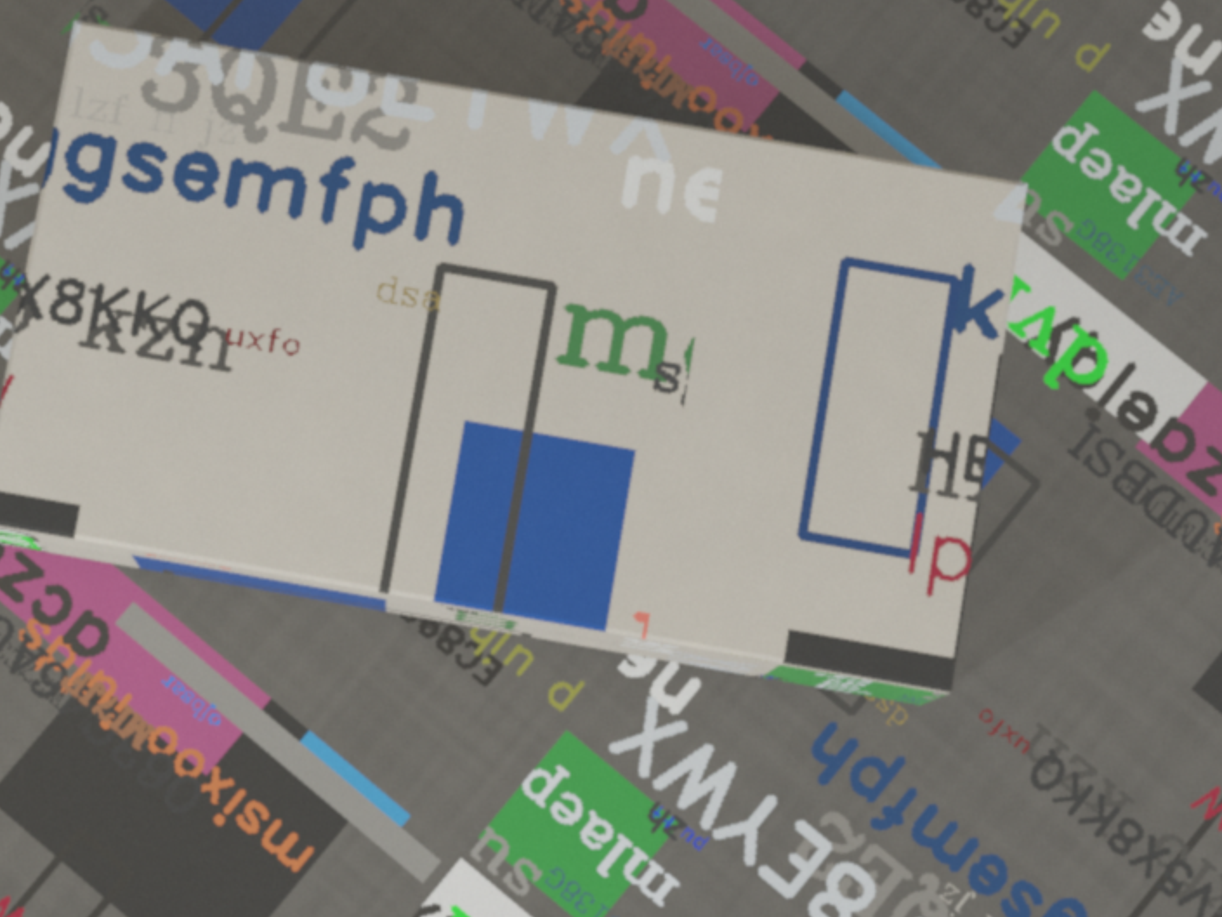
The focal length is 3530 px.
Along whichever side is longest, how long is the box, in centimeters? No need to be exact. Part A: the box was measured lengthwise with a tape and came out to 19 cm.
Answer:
19 cm
